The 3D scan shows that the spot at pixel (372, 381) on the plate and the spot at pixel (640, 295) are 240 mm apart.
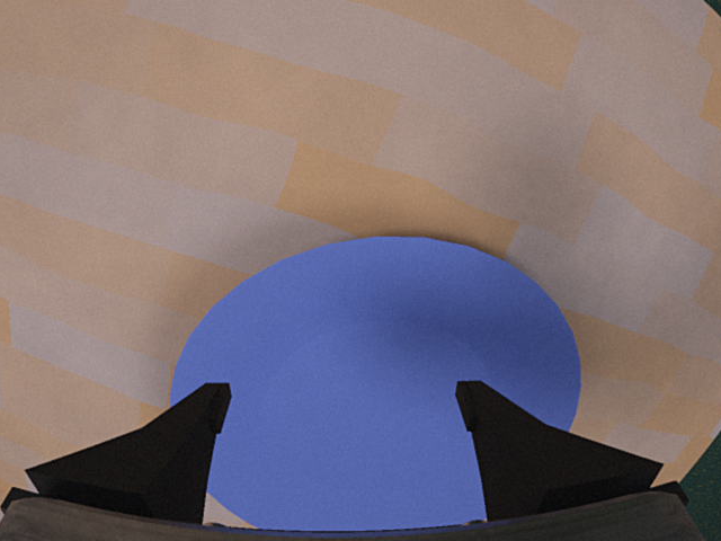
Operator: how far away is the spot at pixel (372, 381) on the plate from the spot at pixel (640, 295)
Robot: 240 mm.
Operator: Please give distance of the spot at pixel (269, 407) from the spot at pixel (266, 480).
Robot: 84 mm.
